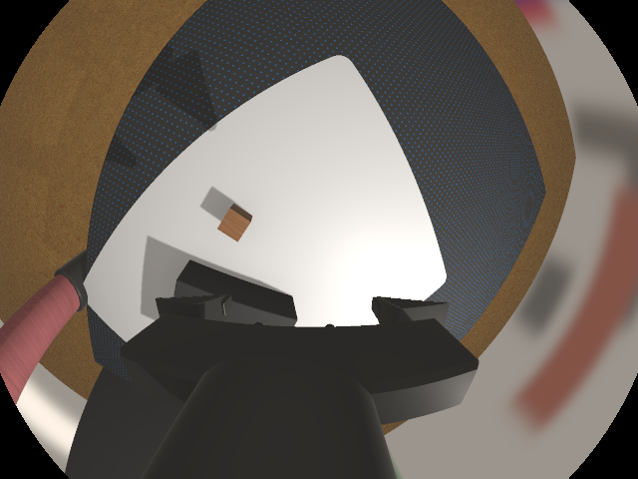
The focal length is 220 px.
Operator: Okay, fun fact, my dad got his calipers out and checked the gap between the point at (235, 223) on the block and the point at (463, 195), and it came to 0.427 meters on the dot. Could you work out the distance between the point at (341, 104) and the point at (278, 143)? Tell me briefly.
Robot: 0.107 meters
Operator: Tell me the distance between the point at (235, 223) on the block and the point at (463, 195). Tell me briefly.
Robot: From what you told me, 0.427 meters.
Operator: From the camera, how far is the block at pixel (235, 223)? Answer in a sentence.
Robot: The camera is 0.26 meters from the block at pixel (235, 223).
